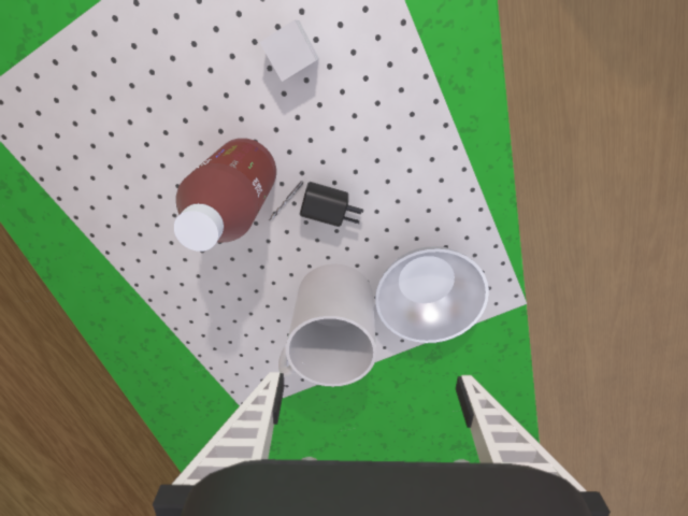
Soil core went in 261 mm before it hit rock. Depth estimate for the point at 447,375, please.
538 mm
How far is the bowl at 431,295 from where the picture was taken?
475 mm
